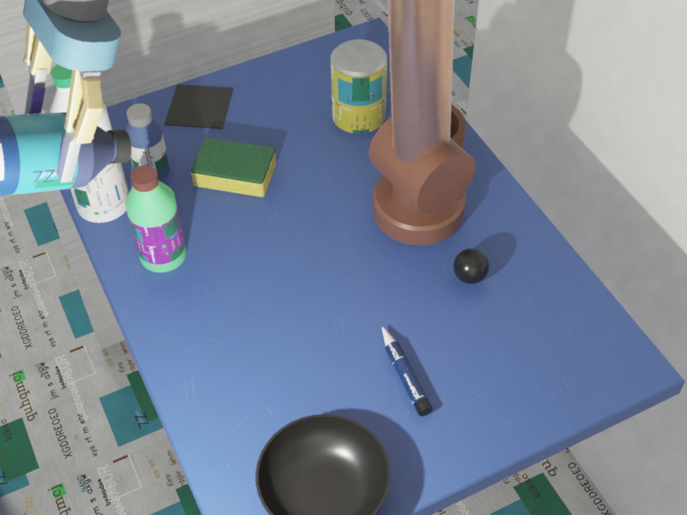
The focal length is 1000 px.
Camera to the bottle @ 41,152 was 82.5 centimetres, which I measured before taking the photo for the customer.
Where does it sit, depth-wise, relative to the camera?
82.5 centimetres, as you mentioned.
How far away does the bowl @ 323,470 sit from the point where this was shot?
105.7 centimetres from the camera.
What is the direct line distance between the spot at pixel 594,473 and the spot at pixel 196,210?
Straight line: 99.8 centimetres.
